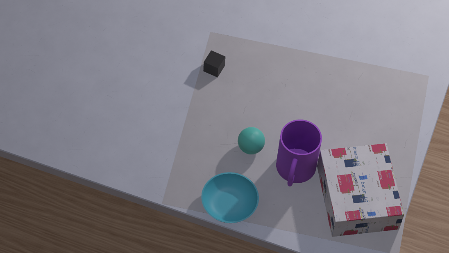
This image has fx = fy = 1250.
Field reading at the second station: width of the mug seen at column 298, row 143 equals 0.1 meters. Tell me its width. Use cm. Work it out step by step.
True size ≈ 10.0 cm, as given
So the width is 10.0 cm.
